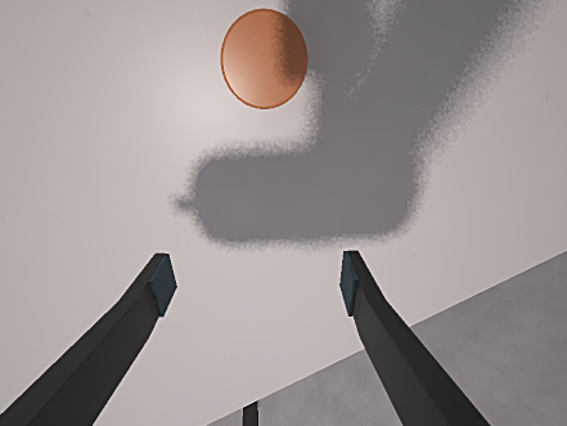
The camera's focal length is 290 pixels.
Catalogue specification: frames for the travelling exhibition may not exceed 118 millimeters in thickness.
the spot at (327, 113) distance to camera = 154 millimeters
